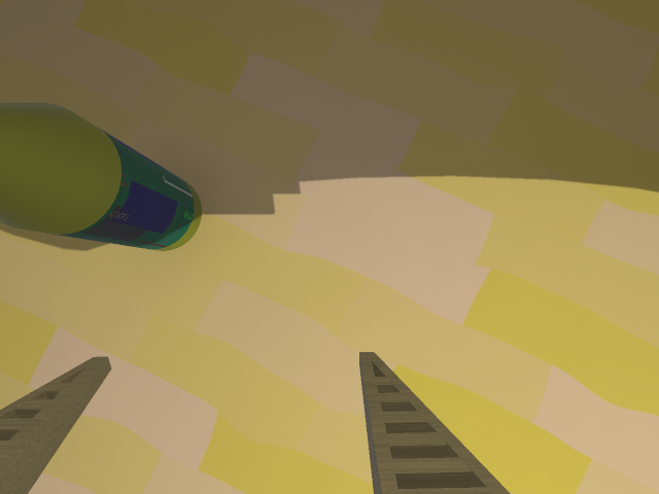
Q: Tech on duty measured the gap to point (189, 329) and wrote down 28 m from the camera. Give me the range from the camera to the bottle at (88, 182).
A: ~16.4 cm
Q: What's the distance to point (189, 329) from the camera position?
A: Roughly 27.8 cm. The 28 m figure must have the wrong number or unit.
